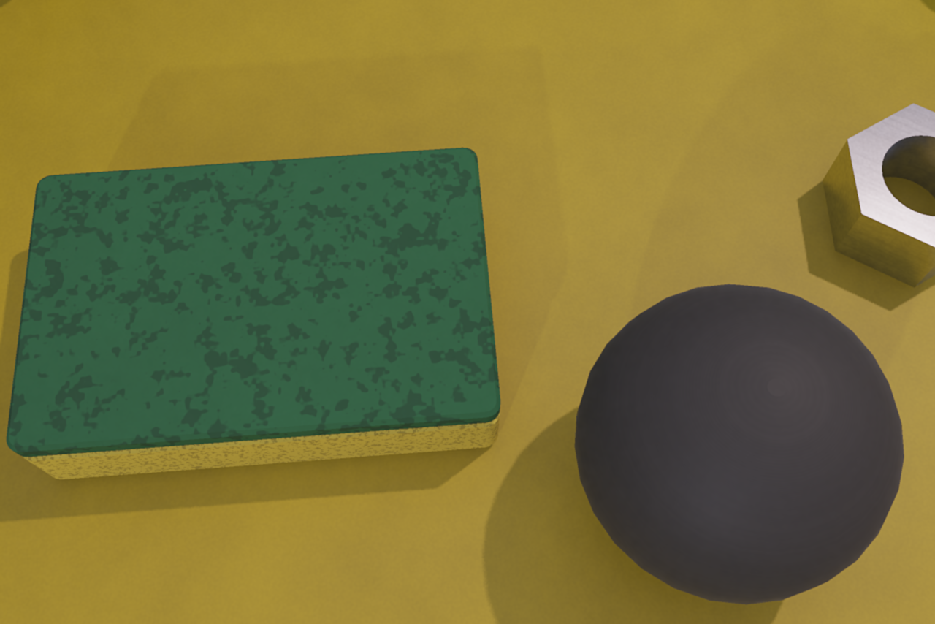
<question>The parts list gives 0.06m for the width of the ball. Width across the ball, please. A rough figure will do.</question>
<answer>0.06m.</answer>
